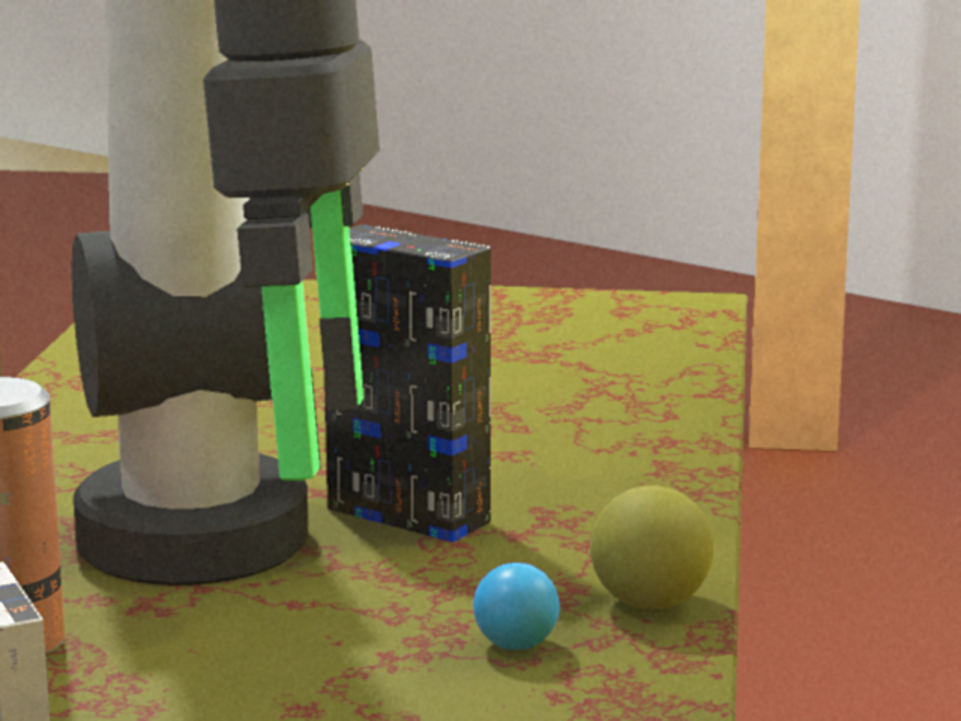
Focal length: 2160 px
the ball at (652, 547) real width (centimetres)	6.2
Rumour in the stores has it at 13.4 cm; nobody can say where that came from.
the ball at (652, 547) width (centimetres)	6.2
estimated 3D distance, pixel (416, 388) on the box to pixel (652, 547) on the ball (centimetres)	18.2
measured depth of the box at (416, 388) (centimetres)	119.7
